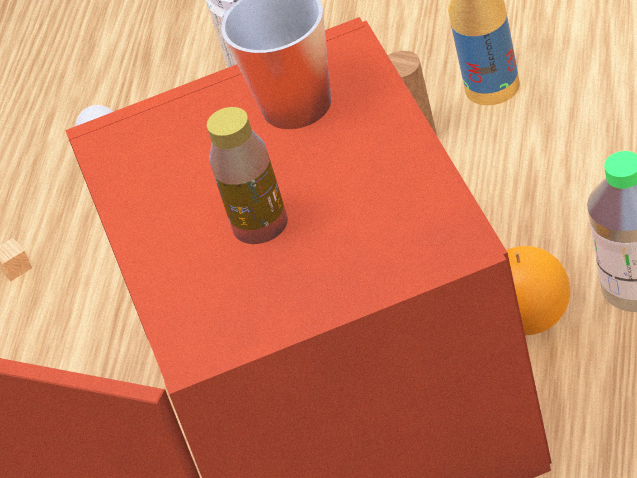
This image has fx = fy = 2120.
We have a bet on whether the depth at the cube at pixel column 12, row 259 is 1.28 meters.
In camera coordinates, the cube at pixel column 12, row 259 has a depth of 1.94 meters.
